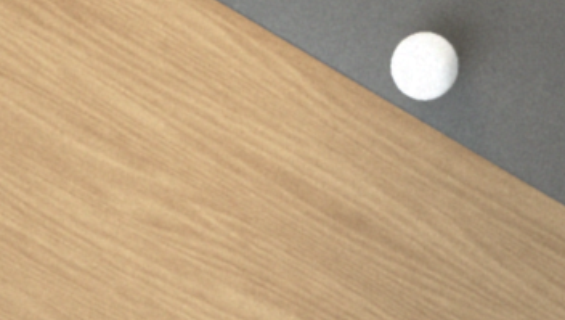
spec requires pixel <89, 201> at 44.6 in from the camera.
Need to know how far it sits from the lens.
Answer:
about 54.7 in
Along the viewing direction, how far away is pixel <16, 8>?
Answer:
about 52.9 in
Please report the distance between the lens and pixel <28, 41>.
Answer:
about 53.2 in
